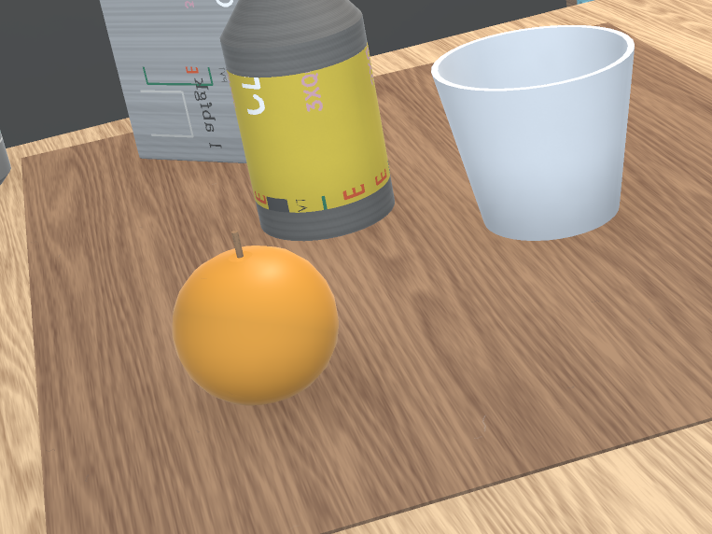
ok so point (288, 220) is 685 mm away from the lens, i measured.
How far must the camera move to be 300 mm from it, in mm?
385 mm
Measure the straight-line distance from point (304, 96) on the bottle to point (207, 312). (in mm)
169 mm
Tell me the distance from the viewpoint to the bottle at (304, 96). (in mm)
655 mm
